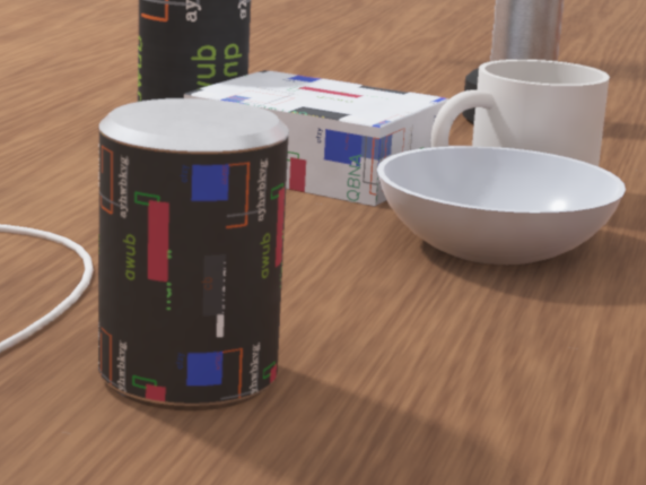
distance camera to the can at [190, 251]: 54 cm.
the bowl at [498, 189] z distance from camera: 83 cm.
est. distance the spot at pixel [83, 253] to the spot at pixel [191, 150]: 22 cm.
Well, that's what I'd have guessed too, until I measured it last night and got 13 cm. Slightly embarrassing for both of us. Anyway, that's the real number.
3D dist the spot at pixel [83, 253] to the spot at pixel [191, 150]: 13 cm.
